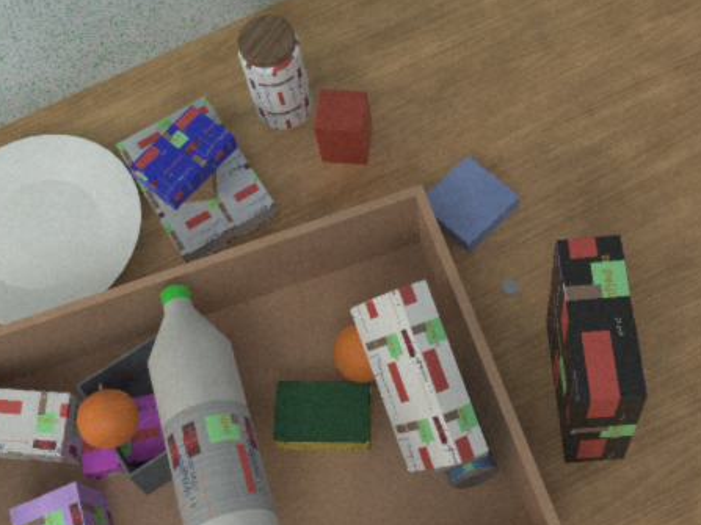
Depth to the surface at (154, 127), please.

approx. 1477 mm

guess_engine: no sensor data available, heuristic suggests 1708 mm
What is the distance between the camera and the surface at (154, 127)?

approx. 1477 mm

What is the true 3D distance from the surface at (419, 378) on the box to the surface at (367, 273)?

approx. 243 mm

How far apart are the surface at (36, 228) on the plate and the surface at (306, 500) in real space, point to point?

approx. 480 mm

